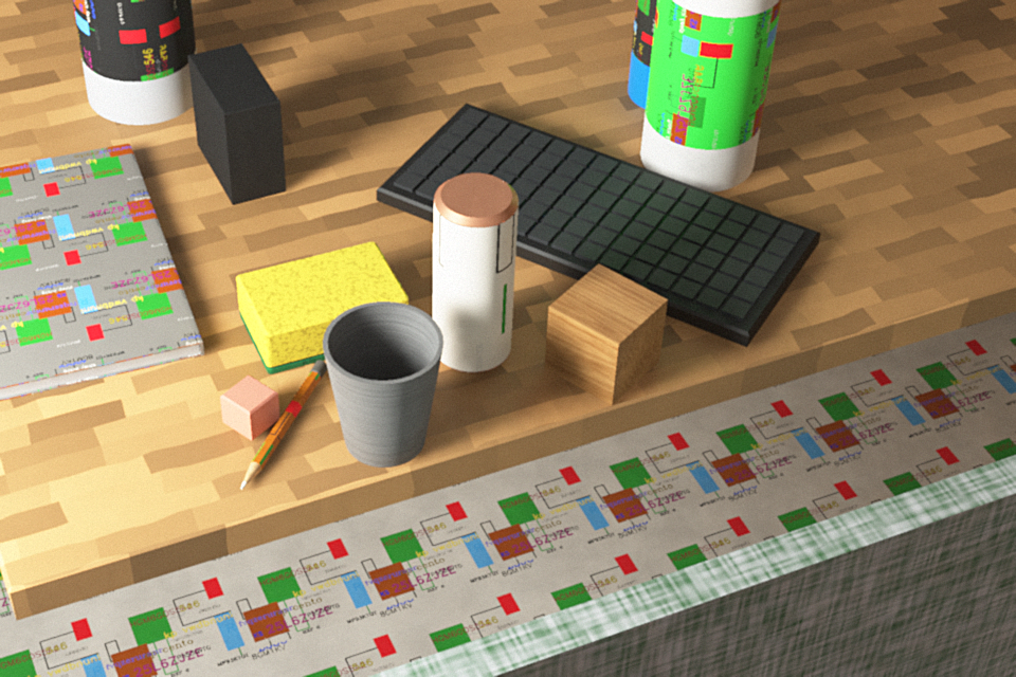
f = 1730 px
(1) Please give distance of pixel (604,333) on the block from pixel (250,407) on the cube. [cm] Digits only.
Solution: 23
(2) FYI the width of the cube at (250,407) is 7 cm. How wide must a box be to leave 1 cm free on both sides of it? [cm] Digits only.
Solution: 9
